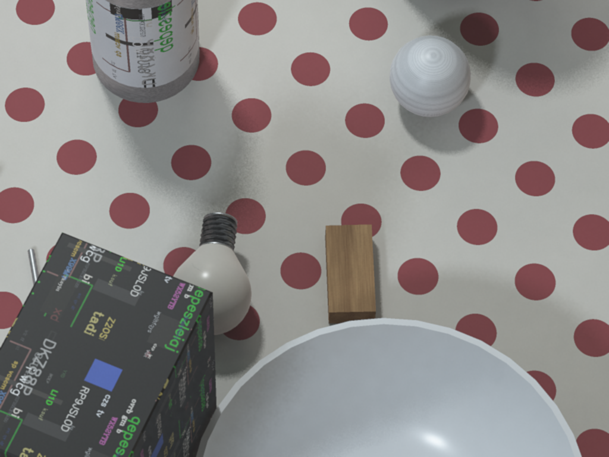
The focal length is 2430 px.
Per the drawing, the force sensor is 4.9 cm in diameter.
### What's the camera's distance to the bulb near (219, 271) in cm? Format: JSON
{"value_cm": 111.9}

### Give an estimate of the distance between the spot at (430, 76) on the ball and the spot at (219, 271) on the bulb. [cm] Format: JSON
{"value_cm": 14.5}

